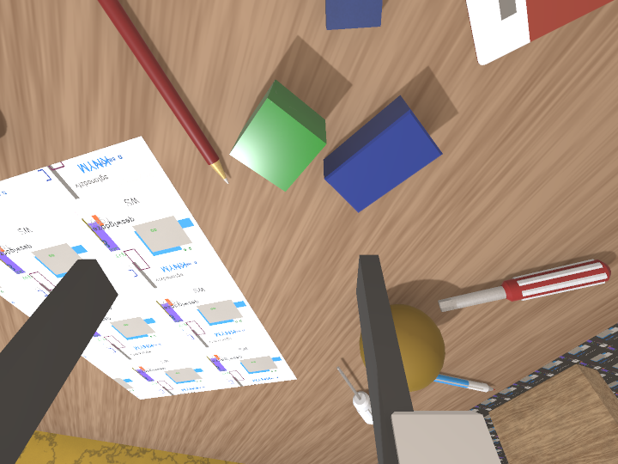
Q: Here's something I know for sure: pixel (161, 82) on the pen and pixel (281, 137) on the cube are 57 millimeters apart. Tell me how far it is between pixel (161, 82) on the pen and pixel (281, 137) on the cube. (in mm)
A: 57 millimeters
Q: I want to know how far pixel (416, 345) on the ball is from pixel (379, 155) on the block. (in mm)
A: Roughly 115 millimeters
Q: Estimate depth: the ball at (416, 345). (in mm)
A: Roughly 184 millimeters
